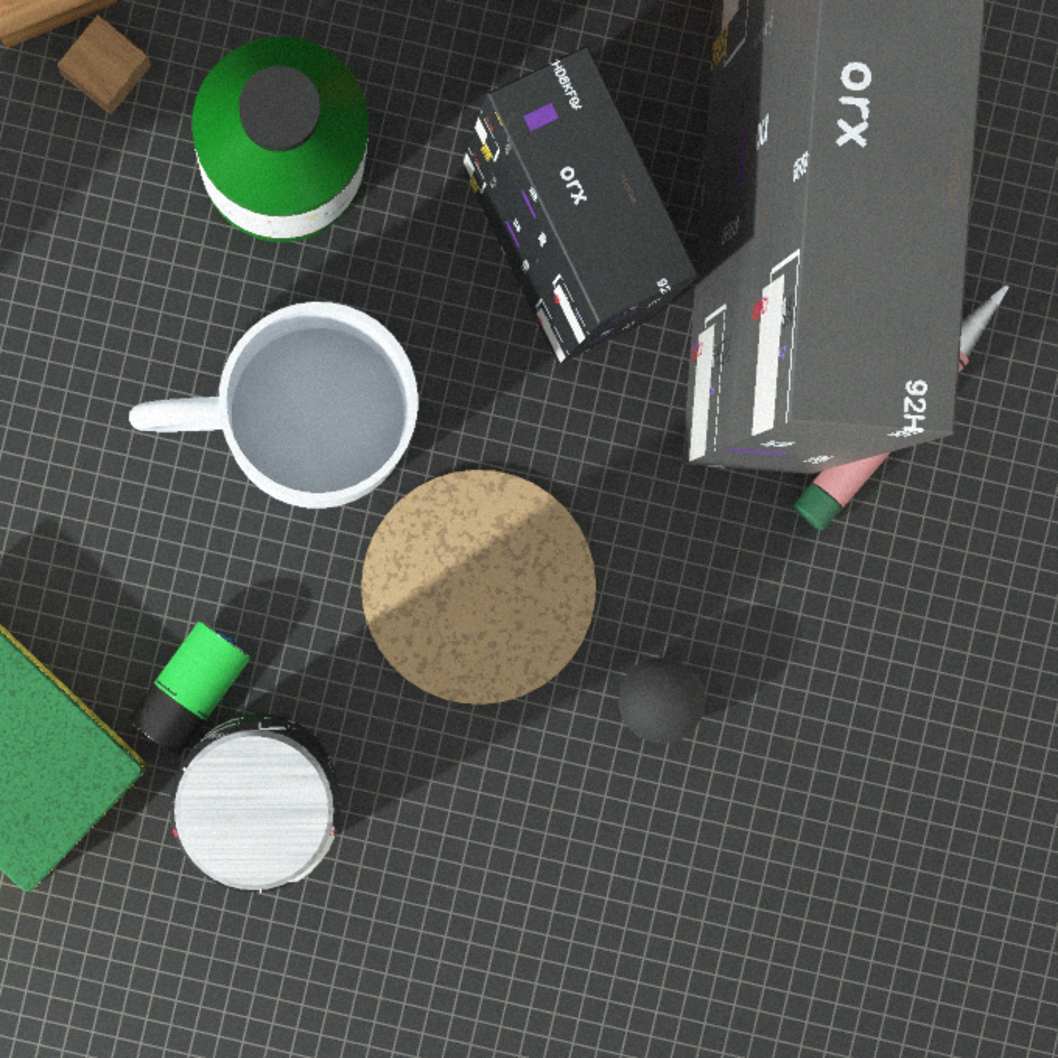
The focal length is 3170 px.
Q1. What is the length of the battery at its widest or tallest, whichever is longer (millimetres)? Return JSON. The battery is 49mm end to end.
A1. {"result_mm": 49}

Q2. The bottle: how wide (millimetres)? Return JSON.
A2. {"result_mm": 64}

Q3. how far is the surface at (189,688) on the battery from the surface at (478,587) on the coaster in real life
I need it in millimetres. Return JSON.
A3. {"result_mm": 124}

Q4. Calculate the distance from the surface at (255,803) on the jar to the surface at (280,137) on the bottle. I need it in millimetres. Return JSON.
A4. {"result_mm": 240}

